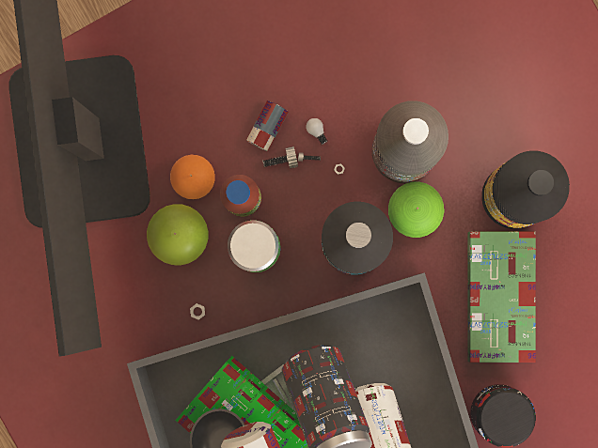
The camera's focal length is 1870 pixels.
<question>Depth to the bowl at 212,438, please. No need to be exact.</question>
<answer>Maybe 2.5 m.</answer>
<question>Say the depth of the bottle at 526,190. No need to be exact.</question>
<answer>Close to 2.2 m.</answer>
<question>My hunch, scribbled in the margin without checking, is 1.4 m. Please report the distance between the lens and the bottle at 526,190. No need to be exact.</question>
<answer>It's 2.2 m away.</answer>
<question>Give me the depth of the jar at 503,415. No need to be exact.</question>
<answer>Estimated at 2.4 m.</answer>
